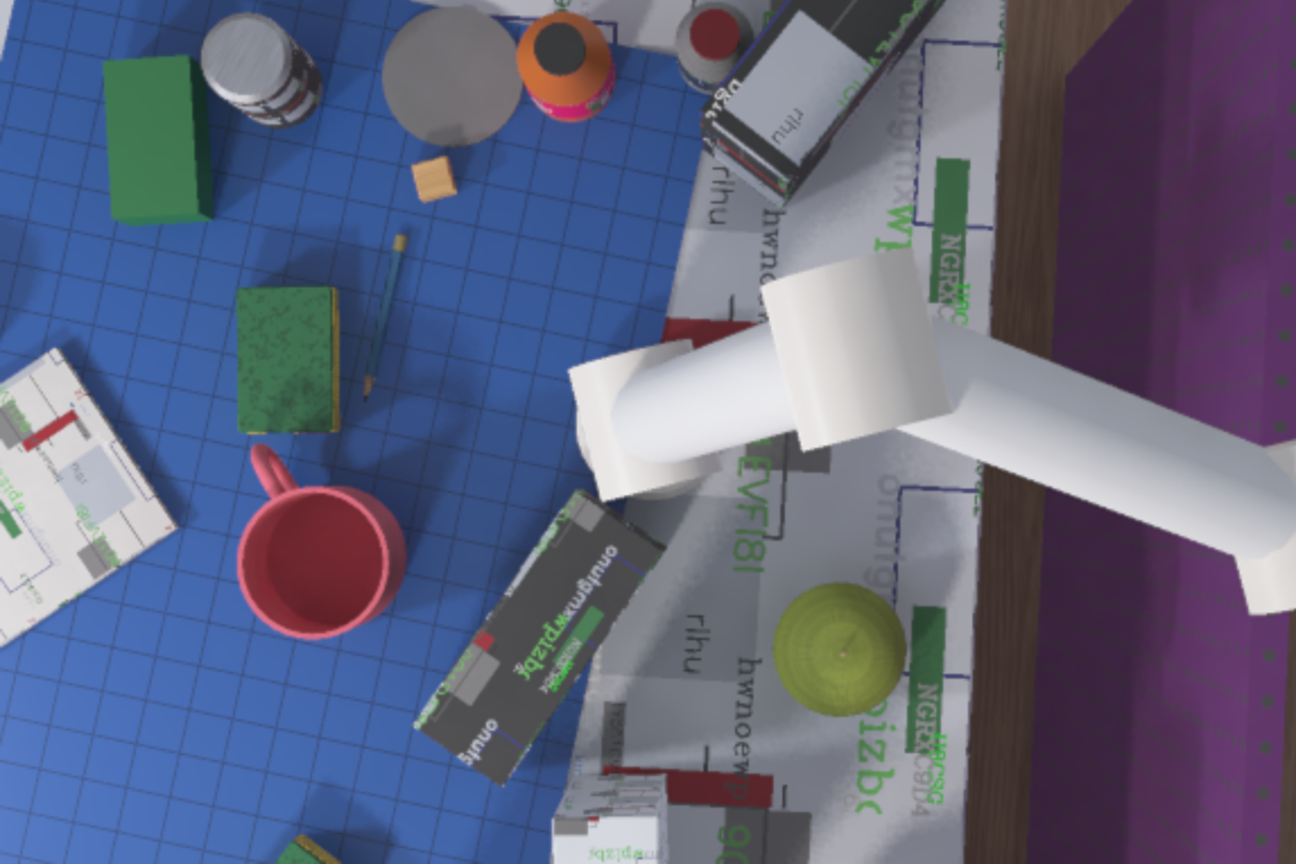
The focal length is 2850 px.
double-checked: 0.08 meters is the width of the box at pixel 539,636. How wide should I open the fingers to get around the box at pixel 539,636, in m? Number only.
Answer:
0.08
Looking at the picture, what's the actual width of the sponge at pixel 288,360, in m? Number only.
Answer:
0.08
